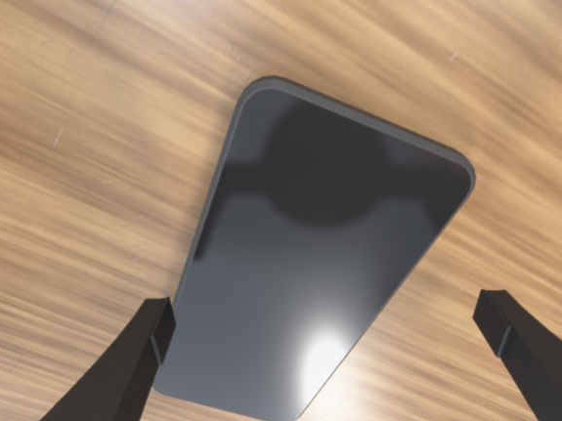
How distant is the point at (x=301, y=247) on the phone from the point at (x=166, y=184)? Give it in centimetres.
4.8 cm
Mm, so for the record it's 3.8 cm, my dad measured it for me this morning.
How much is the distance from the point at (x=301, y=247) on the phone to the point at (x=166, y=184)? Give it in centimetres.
3.8 cm
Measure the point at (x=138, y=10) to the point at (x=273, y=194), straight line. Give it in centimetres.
4.7 cm
